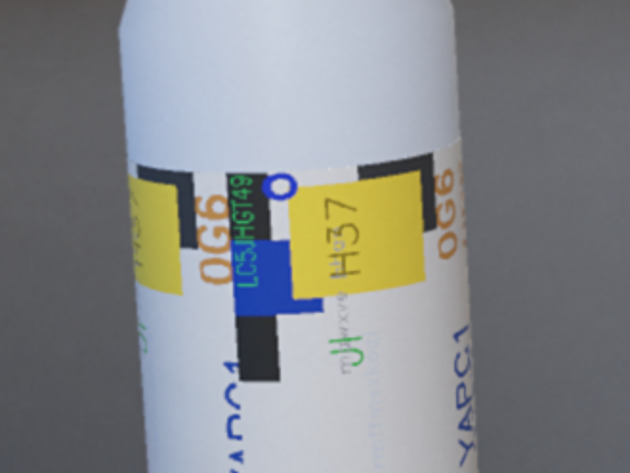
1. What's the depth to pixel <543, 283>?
about 1.051 m
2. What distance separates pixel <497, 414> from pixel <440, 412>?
about 0.292 m
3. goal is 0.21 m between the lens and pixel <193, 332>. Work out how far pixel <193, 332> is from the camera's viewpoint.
about 0.583 m
